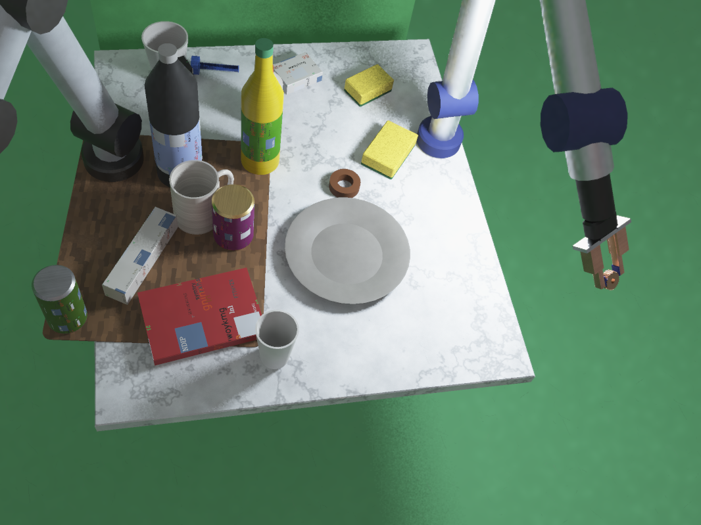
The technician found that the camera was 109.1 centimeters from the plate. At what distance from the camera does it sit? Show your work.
Depth: about 109.1 cm, as given
There's nothing to calculate: the depth is 109.1 cm.
